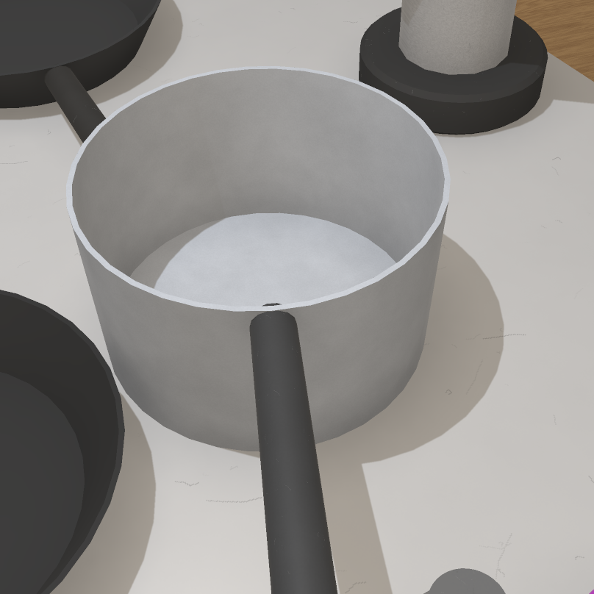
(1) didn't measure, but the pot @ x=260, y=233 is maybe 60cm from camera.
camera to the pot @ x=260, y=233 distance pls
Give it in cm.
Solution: 62.4cm
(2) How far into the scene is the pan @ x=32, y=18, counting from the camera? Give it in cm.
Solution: 81.9cm
